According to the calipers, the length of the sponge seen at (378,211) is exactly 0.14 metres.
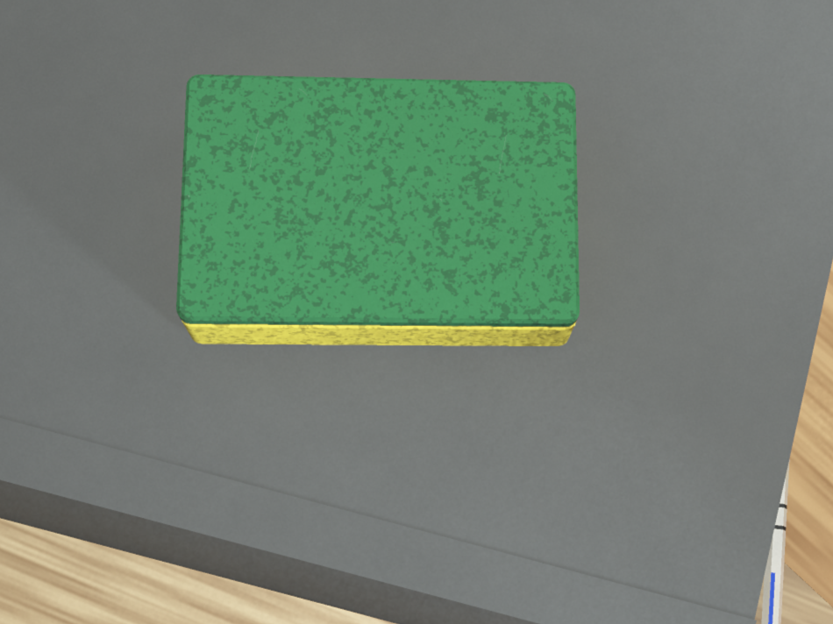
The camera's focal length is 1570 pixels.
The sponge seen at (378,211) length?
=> 0.14 metres
